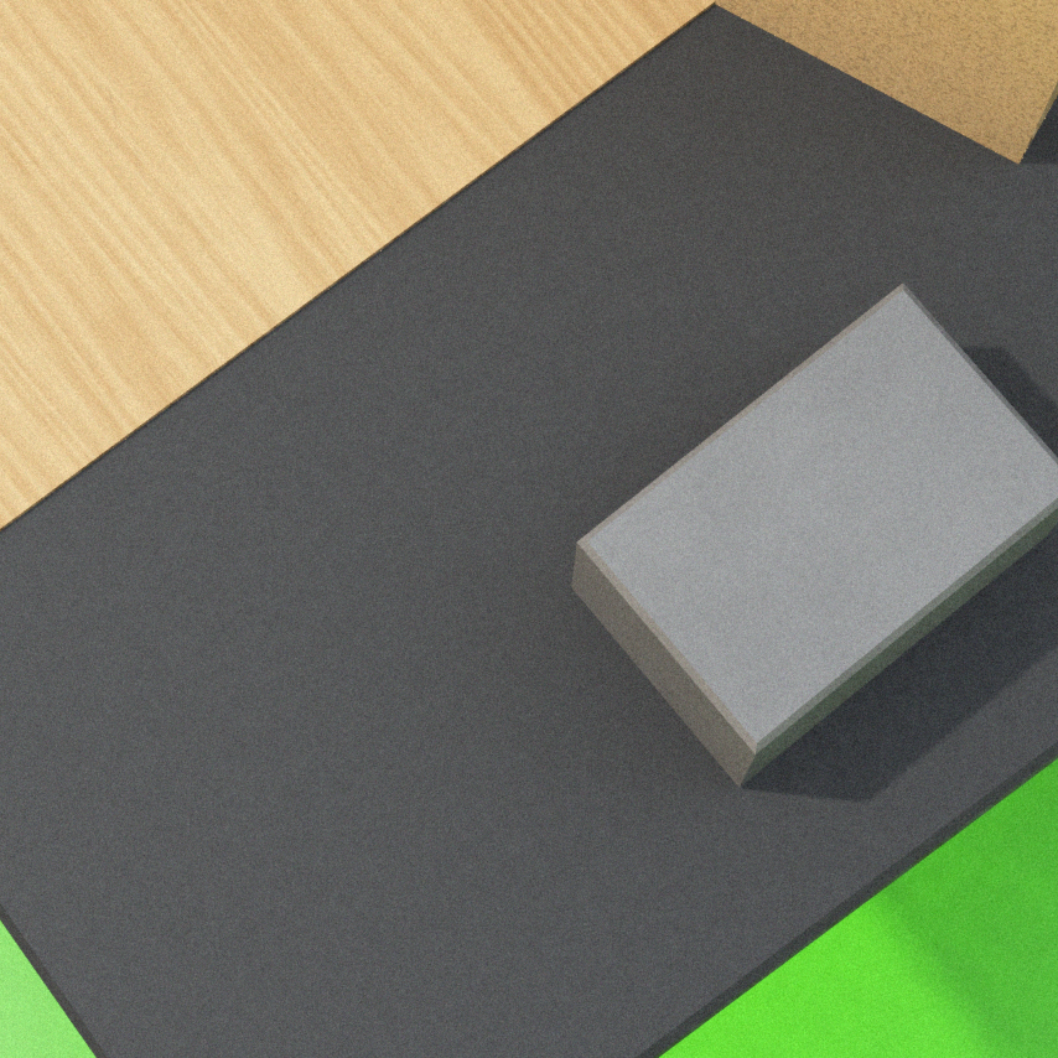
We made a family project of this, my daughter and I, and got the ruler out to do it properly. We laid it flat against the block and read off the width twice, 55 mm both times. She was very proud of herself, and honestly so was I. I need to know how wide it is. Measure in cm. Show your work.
Physical size ≈ 5.5 cm (your figure)
Answer: 5.5 cm
